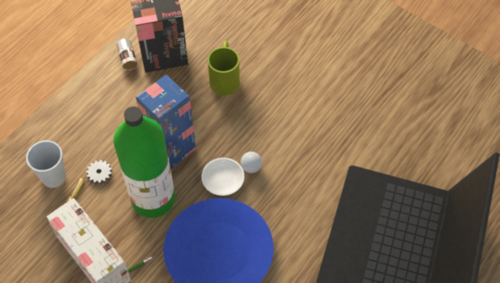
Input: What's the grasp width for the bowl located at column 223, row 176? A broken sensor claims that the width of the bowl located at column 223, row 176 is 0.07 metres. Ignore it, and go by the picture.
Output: 0.08 metres
